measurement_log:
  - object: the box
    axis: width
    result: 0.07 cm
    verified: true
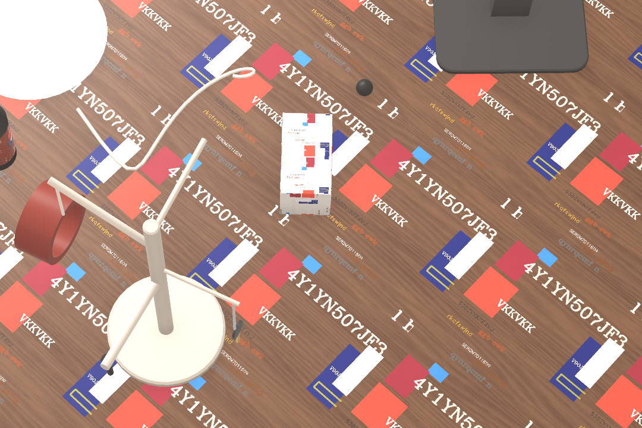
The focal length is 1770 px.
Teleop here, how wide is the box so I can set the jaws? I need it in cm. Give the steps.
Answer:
0.07 cm can't be right, so I'll go by the picture.
Distance ≈ 241.6 cm
Opposite edges: (281, 163), (331, 164)
Size in the image = √((331 - 281)² + (164 - 163)²) = 50 px
Actual size = distance × size in the image / focal length = 241.6 × 50 / 1770 = 6.8 cm
